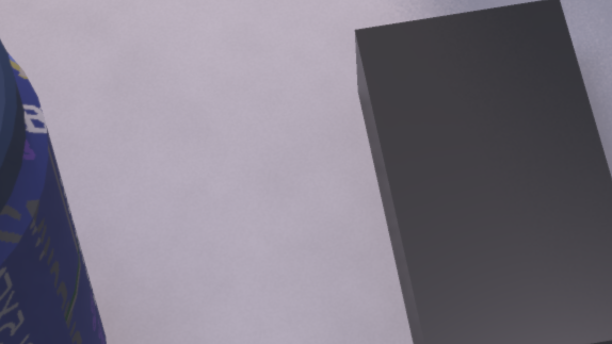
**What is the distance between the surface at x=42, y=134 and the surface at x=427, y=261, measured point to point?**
Approximately 11.1 centimeters.

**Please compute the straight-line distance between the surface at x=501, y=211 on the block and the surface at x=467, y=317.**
About 3.2 centimeters apart.

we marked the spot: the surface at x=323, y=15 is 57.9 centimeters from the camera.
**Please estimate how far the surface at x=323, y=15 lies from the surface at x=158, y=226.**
Straight line: 8.2 centimeters.

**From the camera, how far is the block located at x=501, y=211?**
50.7 centimeters.

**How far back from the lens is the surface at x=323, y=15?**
Depth: 57.9 centimeters.

